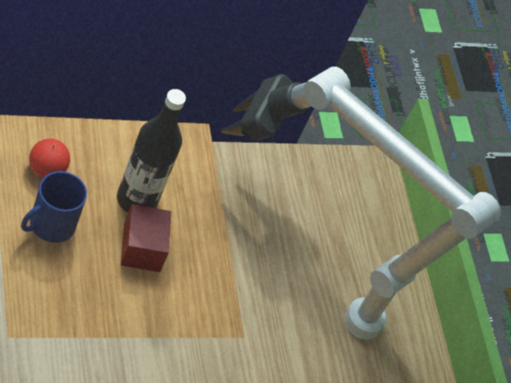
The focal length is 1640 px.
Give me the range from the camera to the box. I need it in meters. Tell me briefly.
2.8 metres or so.
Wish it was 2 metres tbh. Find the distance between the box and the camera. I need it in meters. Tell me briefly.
Maybe 2.8 metres.
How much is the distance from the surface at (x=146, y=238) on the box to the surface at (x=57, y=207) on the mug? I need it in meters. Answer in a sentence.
They're about 0.18 metres apart.
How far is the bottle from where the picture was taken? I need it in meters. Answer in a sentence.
Its depth is about 2.77 metres.
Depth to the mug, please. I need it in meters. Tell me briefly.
Estimated at 2.86 metres.
